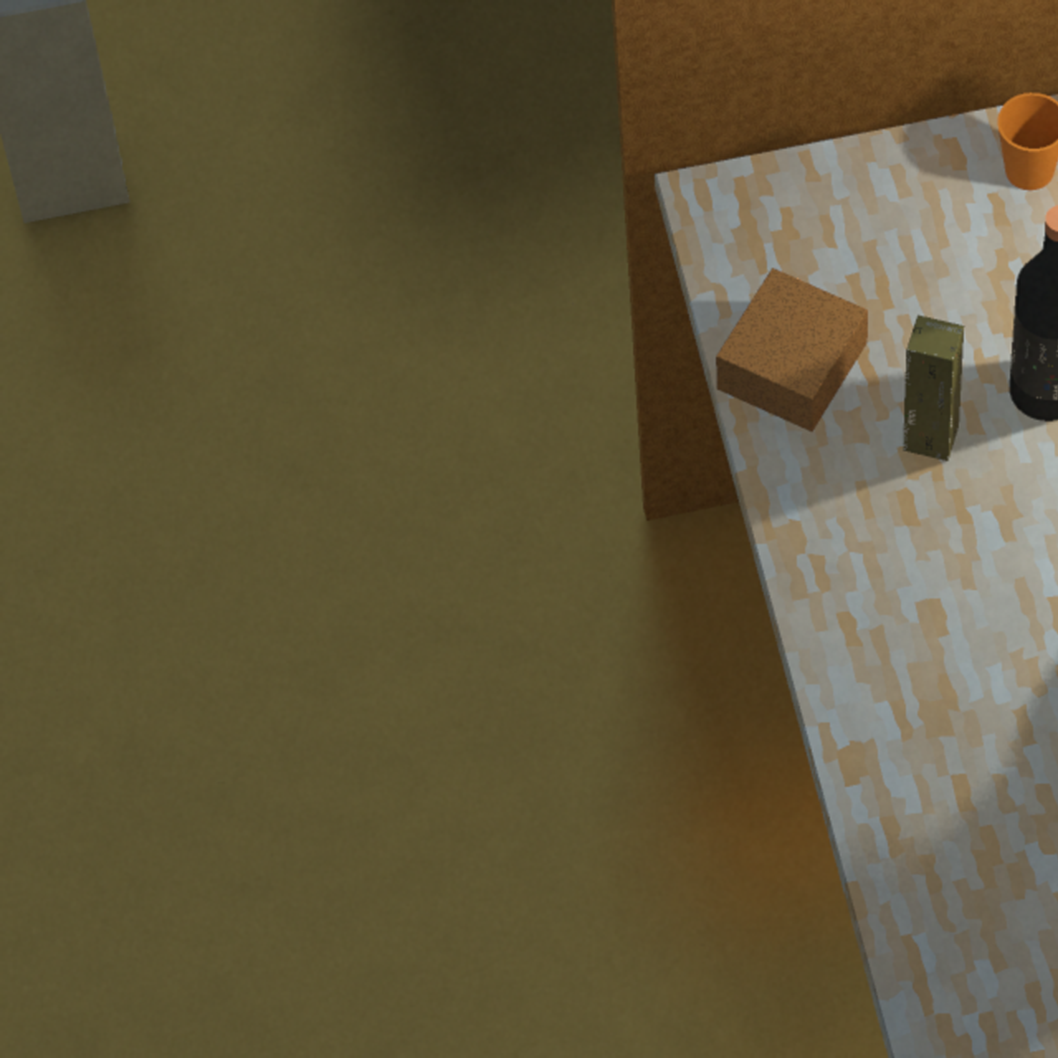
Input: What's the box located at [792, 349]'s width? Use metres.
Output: roughly 0.12 metres
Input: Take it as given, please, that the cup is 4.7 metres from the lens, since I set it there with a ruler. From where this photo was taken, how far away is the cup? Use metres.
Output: 4.7 metres
